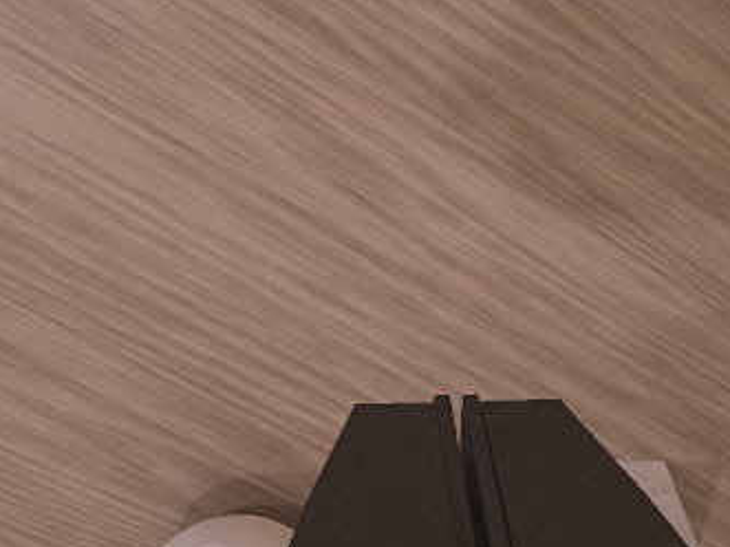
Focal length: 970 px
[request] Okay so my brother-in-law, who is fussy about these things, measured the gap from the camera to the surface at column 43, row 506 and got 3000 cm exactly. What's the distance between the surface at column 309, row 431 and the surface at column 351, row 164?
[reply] 5.9 cm.
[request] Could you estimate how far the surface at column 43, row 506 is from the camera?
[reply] I think there's been a mix-up: it looks like 19.9 cm, not 3000 cm.
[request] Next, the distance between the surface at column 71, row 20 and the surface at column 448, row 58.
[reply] 5.8 cm.
